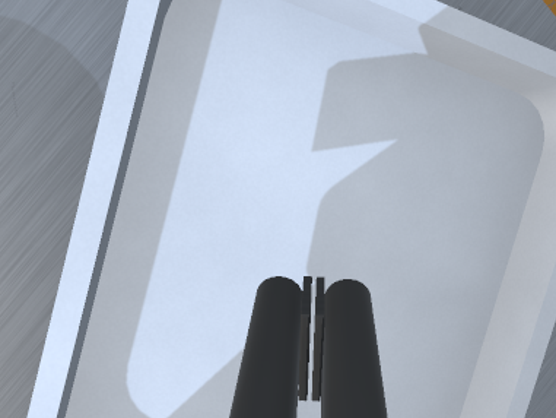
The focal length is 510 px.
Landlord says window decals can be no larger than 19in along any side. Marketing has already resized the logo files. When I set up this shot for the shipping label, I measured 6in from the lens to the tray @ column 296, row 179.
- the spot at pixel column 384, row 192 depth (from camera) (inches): 6
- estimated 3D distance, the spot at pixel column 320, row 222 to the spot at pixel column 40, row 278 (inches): 3
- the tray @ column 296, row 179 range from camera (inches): 6
